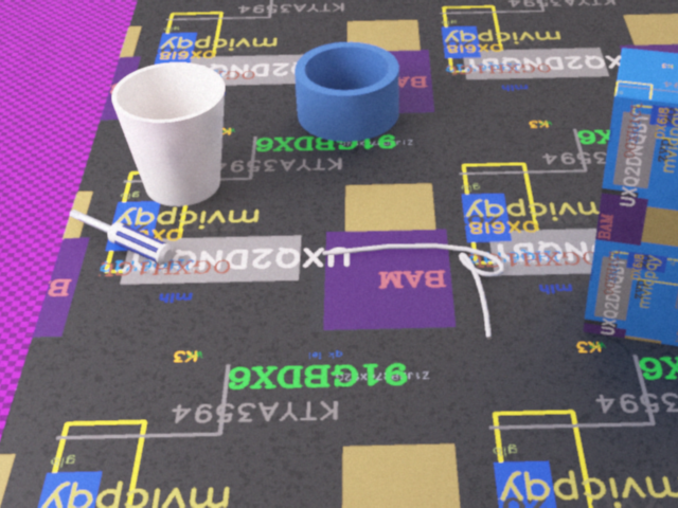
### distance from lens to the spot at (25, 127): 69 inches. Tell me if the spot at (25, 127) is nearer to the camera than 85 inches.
yes

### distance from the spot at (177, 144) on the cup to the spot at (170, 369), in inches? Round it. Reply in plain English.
The spot at (177, 144) on the cup and the spot at (170, 369) are 6 inches apart.

